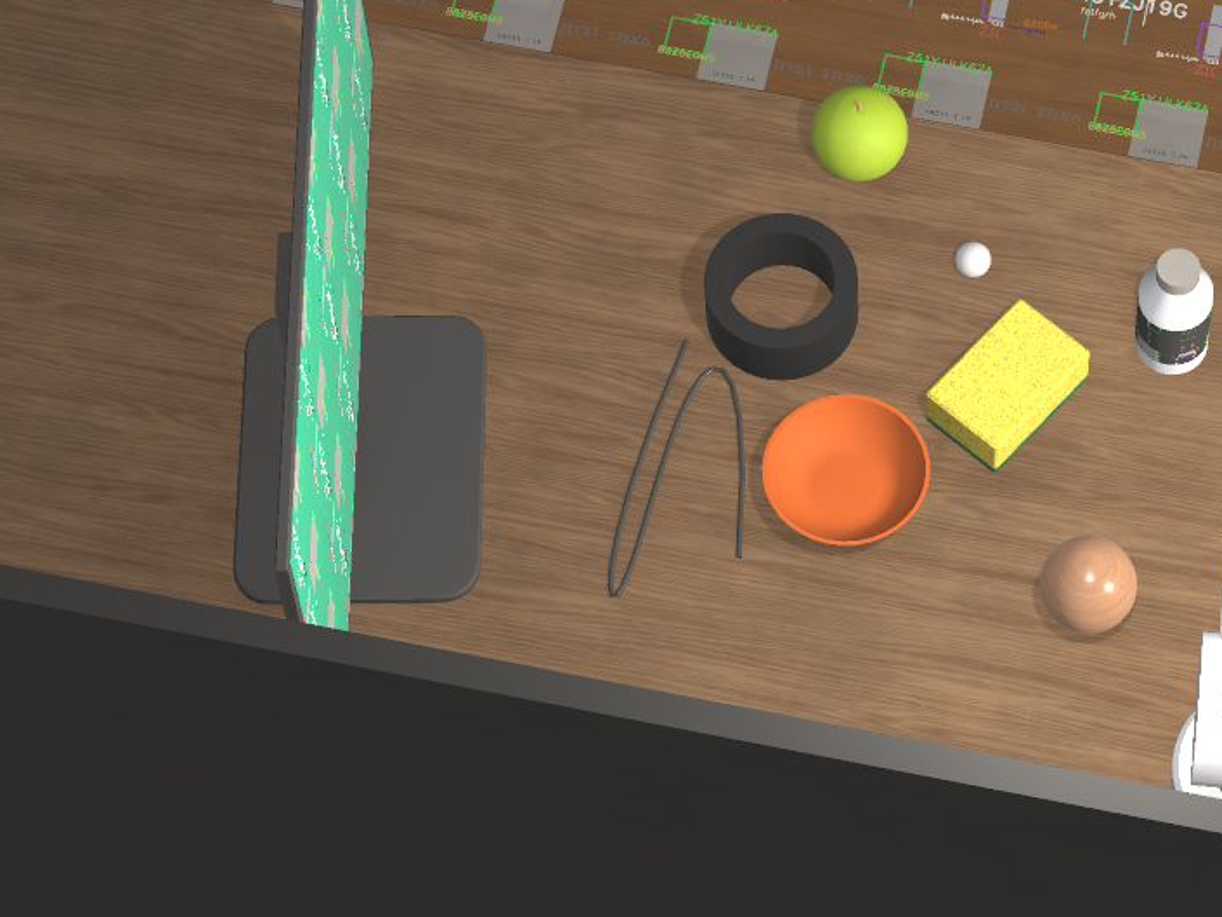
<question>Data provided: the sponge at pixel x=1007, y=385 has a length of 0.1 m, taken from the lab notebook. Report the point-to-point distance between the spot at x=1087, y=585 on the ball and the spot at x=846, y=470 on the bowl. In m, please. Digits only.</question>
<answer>0.2</answer>
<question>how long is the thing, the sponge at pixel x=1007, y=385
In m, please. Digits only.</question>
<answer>0.1</answer>
